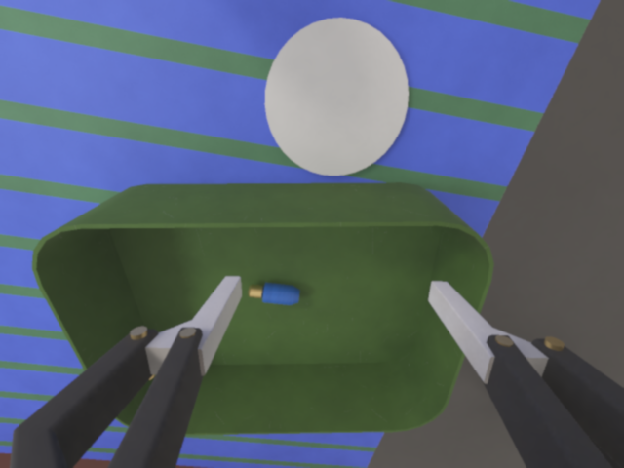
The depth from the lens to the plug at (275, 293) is 25.7 centimetres.
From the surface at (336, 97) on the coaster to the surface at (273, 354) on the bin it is 26.3 centimetres.
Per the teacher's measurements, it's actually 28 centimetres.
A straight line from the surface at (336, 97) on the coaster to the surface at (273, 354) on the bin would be 28 centimetres long.
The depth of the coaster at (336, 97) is 21.2 centimetres.
